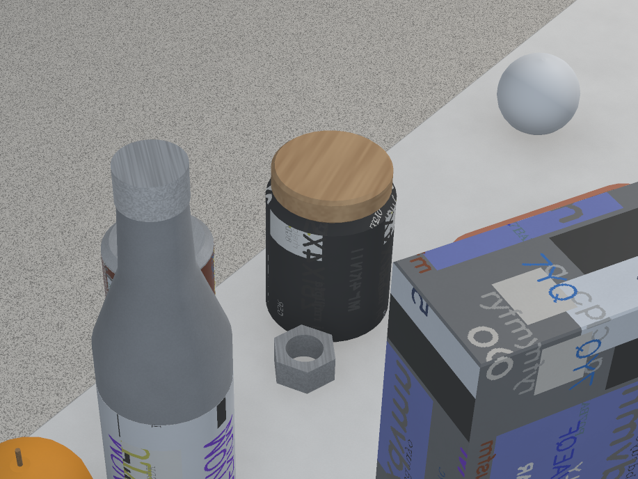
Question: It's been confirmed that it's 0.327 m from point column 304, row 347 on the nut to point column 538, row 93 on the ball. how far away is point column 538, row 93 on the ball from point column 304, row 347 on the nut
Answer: 0.327 m

